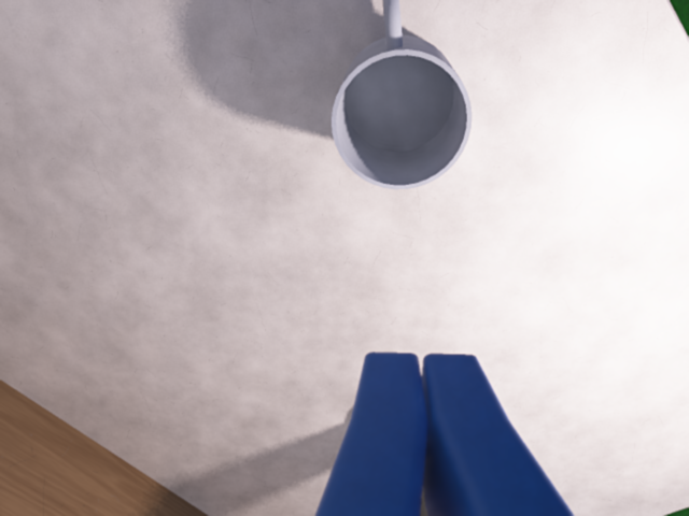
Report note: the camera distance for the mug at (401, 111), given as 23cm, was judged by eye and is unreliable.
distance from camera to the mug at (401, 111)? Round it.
38cm.

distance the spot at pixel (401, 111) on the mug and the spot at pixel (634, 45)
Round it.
17cm.

